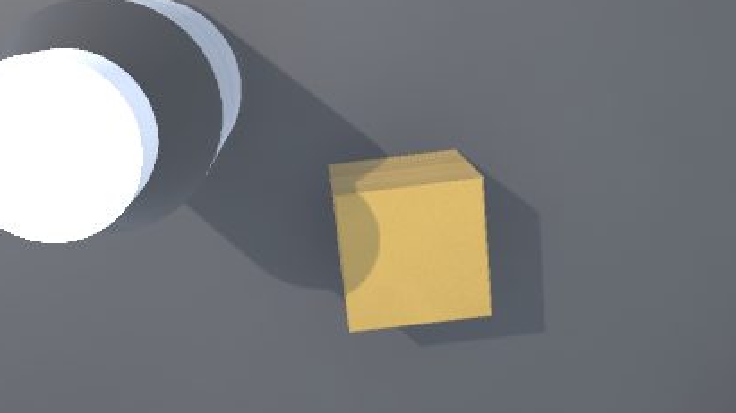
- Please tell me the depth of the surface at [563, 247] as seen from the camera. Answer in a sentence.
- Seen from the camera, the surface at [563, 247] lies at a depth of 0.235 m.
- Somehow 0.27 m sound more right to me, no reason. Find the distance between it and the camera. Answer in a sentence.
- In camera coordinates, the surface at [563, 247] has a depth of 0.235 m.
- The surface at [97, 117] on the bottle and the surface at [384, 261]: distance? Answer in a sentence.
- Going straight from the surface at [97, 117] on the bottle to the surface at [384, 261] covers 0.095 m.
